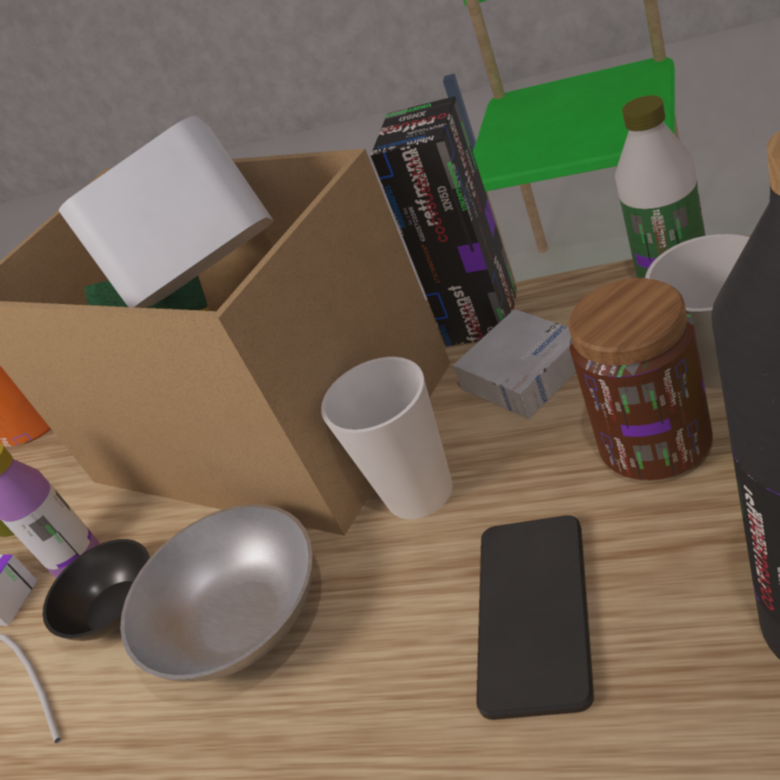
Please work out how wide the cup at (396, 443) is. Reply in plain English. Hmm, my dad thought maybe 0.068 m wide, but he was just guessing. Looks like 0.067 m.
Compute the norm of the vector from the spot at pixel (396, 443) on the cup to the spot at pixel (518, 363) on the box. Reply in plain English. Straight line: 0.159 m.
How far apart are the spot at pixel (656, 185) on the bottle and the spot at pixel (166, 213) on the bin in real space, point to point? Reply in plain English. It's about 0.367 m.
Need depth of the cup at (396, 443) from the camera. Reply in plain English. 0.639 m, roughly.
